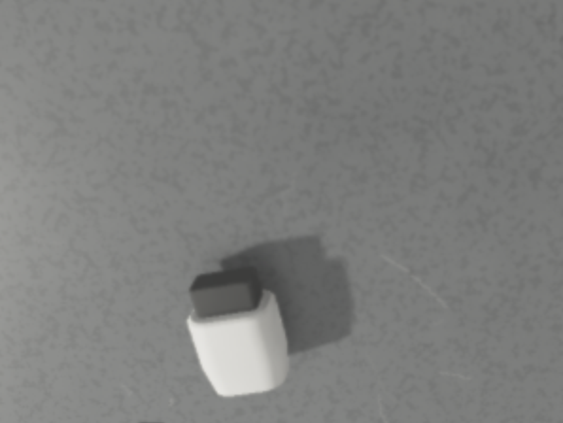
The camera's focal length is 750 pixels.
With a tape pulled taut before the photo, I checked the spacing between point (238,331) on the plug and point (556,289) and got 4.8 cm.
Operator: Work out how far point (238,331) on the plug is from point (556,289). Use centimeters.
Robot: 4.8
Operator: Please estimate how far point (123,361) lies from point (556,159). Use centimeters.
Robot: 7.5
